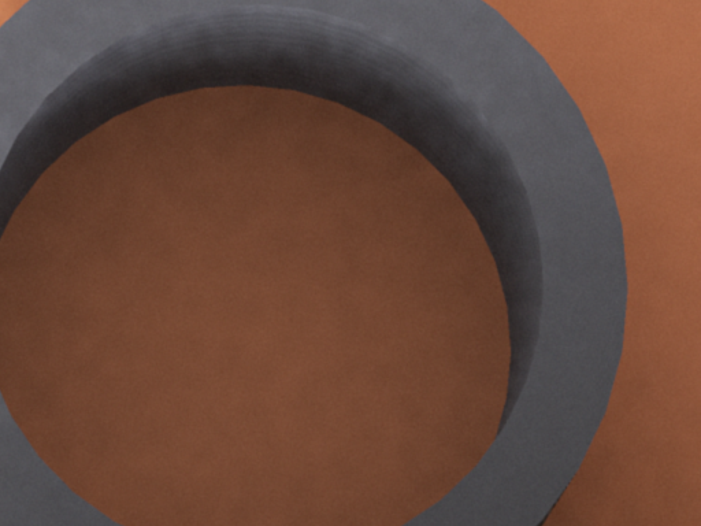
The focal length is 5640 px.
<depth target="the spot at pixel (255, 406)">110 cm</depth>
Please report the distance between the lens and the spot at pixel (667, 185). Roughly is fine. 111 cm
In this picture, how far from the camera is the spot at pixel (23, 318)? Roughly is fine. 110 cm
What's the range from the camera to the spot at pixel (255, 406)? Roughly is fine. 110 cm
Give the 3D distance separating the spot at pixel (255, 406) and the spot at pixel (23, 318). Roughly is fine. 5 cm
